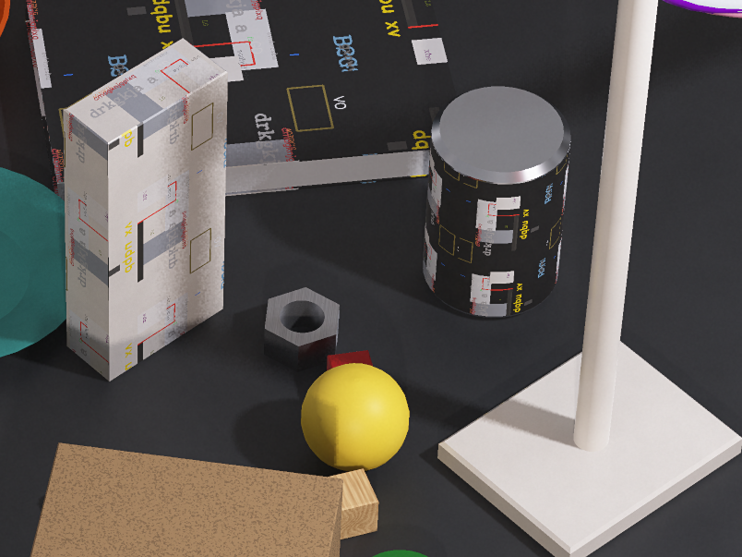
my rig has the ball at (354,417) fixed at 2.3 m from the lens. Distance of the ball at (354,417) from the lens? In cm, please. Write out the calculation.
Distance from the camera = 230.0 cm (as stated)
No estimate is needed, so the answer is 230.0 cm.
